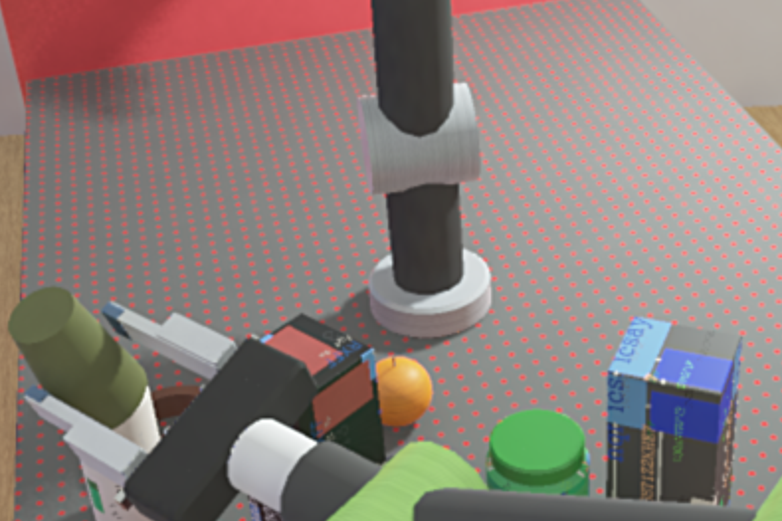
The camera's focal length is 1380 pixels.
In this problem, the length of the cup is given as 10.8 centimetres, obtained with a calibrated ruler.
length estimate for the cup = 10.8 centimetres
